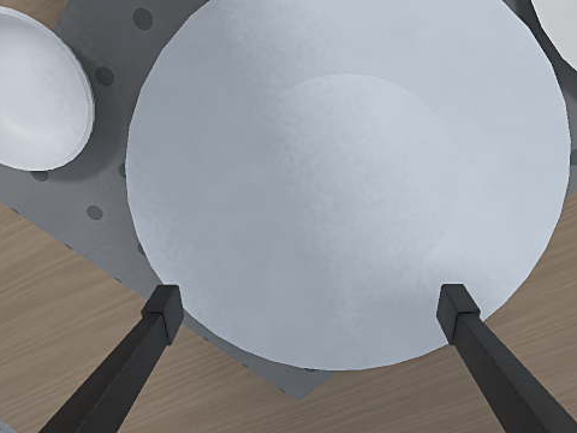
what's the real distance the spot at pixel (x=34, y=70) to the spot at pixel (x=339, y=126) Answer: 17.8 cm.
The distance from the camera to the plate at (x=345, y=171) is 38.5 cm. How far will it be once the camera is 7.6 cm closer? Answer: 30.9 cm.
